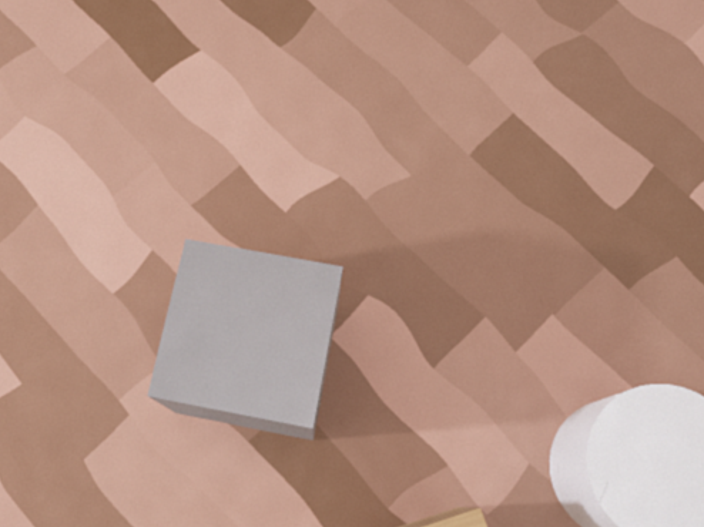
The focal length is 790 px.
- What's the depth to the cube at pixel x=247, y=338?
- 0.187 m
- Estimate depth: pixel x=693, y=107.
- 0.254 m
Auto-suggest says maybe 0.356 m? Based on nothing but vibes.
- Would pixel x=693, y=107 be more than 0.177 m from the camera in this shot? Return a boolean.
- True
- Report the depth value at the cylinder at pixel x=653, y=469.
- 0.192 m
